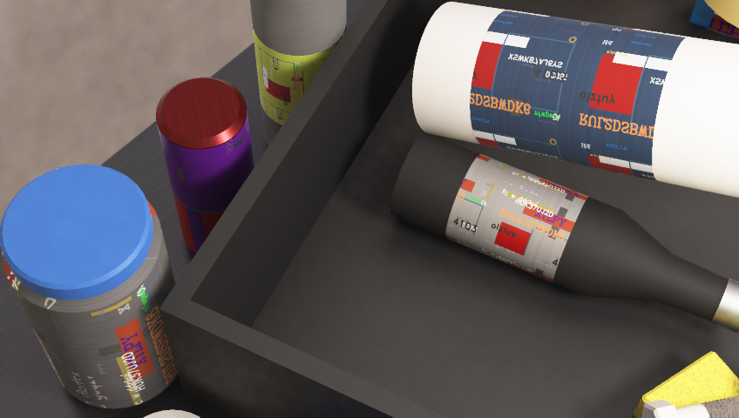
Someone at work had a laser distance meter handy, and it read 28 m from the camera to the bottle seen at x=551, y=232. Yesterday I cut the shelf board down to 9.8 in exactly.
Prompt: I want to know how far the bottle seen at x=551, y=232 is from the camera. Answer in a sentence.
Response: About 27.6 in, going by the photo. Is 28 m a typo?

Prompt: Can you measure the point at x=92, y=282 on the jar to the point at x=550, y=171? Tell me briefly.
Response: It comes to 13.9 in.

